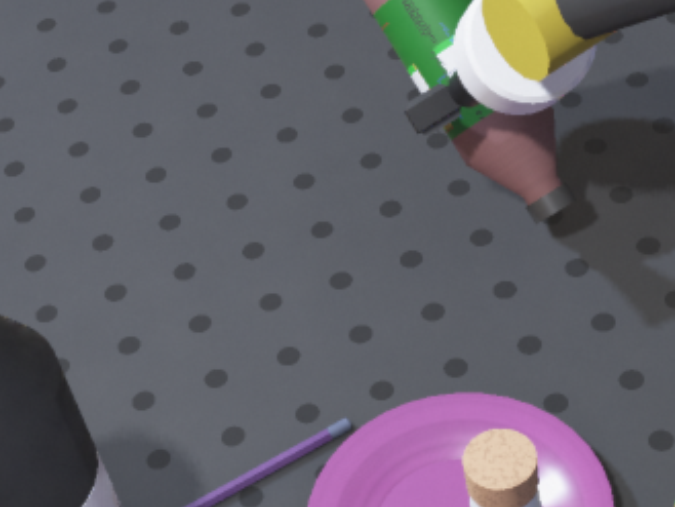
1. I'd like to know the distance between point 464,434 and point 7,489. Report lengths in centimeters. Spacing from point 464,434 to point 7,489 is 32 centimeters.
32
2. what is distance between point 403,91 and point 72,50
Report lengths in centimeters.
26.5
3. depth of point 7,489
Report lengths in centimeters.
86.7
